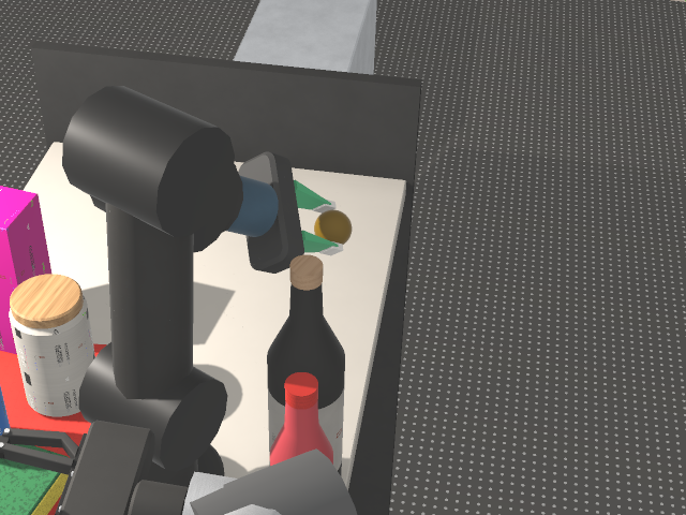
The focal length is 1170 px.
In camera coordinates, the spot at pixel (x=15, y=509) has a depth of 45.9 inches.
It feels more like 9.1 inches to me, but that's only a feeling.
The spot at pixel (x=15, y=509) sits 45.9 inches from the camera.
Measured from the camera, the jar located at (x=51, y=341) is 48.4 inches away.
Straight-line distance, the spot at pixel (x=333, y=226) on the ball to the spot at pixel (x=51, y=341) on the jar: 12.9 inches.
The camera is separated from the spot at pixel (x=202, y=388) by 43.3 inches.
